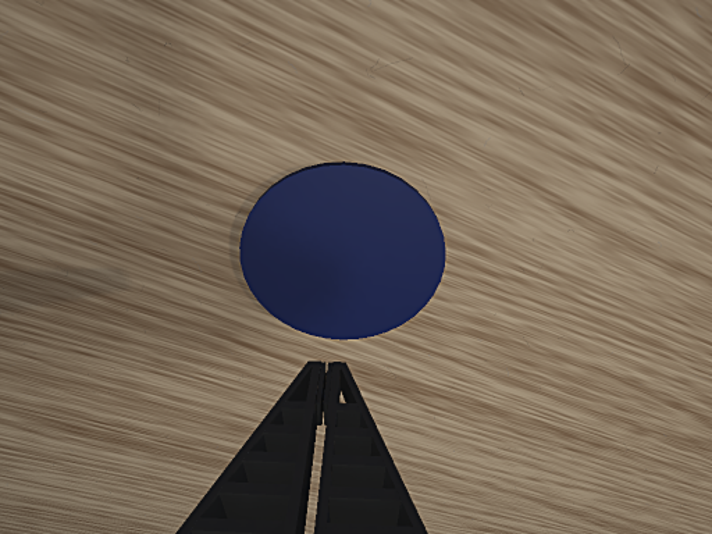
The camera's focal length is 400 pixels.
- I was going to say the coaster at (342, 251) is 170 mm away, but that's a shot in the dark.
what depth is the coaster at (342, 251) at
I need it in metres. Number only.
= 0.179
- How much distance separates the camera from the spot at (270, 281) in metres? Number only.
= 0.188
